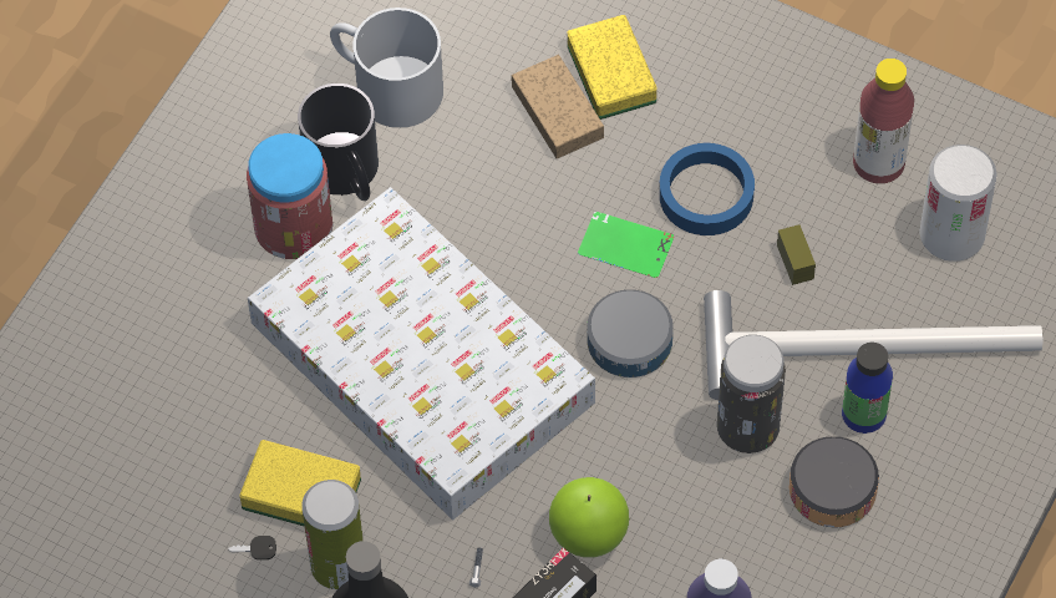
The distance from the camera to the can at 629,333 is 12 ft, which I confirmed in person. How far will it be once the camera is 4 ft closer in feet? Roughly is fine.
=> 8 ft
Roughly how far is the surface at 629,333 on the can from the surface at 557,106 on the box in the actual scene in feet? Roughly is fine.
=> Approximately 1 ft
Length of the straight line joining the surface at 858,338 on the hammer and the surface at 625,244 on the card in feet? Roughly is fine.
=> Approximately 1 ft
